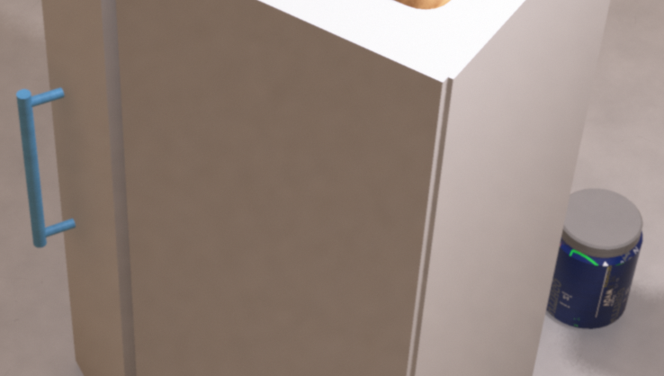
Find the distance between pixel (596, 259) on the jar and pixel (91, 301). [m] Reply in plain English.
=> ~0.458 meters
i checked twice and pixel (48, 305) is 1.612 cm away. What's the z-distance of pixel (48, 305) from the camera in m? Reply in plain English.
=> That 1.612 cm doesn't fit this picture. I'd estimate 1.612 meters.
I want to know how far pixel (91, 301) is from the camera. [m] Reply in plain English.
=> I'd estimate 1.43 meters.
